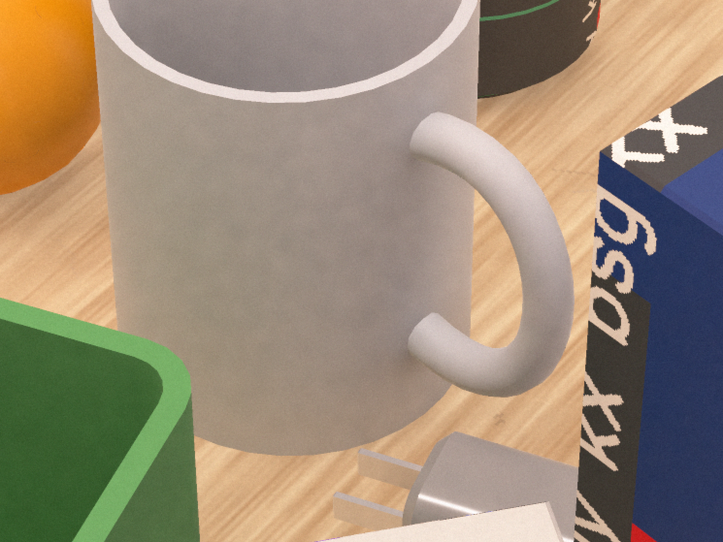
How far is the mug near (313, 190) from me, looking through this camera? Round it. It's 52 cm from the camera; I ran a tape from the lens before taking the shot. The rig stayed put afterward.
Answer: Depth: 52 cm.
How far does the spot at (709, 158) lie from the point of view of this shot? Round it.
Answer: 37 cm from the camera.
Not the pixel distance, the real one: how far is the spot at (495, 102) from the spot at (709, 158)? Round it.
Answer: Straight line: 27 cm.
